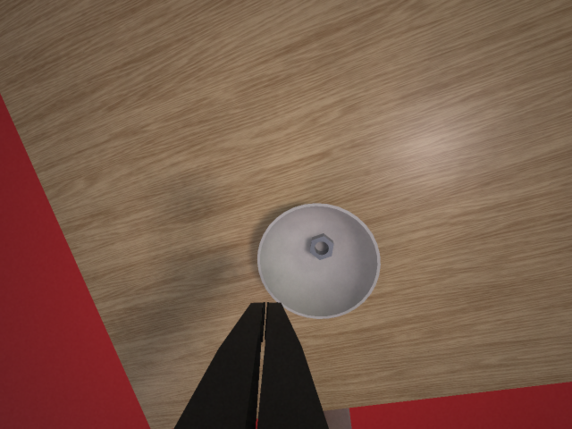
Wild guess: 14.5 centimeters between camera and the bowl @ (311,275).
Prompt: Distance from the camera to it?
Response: 29 centimeters.

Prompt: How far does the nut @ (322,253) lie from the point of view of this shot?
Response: 27.5 centimeters.

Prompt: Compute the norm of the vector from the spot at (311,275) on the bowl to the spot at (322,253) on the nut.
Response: 3.6 centimeters.

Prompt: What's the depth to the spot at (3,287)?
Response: 134.2 centimeters.

